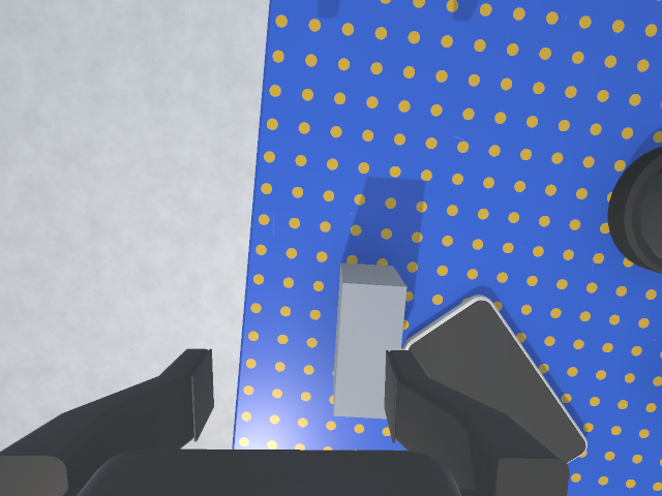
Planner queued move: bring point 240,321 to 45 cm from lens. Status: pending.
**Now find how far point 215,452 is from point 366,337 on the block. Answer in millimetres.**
178

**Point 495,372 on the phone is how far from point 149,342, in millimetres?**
1237

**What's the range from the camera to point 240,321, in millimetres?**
1302

